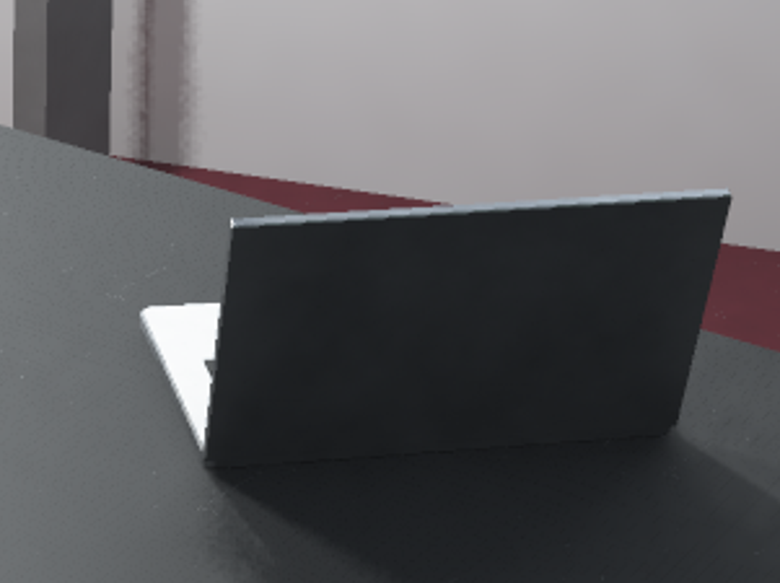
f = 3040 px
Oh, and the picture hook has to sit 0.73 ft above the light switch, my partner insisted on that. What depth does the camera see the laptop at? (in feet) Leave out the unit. 6.3
